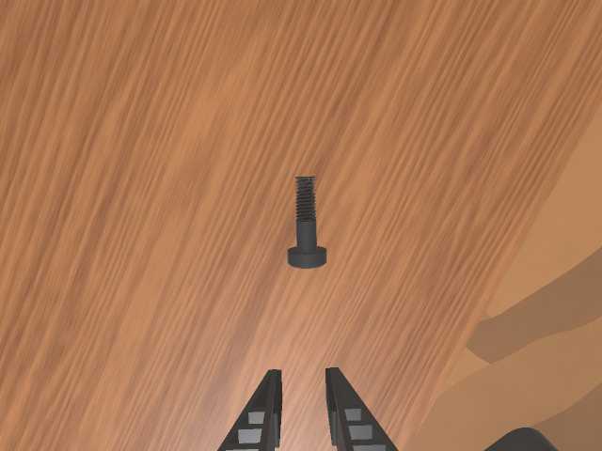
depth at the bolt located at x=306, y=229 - 12 centimeters.
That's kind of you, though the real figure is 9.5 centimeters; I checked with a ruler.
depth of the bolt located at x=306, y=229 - 9.5 centimeters.
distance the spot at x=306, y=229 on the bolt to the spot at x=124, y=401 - 8.8 centimeters.
